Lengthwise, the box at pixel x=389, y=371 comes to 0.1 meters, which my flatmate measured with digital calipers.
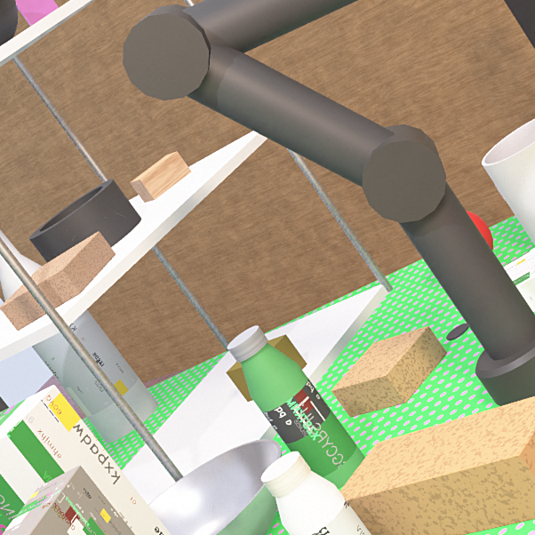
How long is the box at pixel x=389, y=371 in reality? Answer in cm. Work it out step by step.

Real size ≈ 10.0 cm (given)
Answer: 10.0 cm
